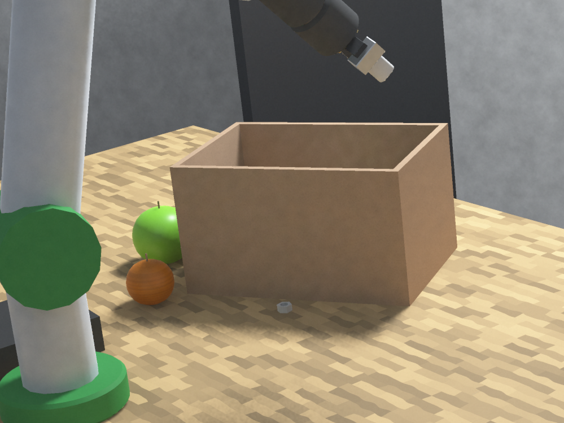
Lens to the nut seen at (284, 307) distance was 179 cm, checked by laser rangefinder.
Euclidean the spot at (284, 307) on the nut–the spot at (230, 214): 14 cm
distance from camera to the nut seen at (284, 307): 179 cm
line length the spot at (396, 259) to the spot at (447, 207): 17 cm
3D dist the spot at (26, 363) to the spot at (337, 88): 164 cm
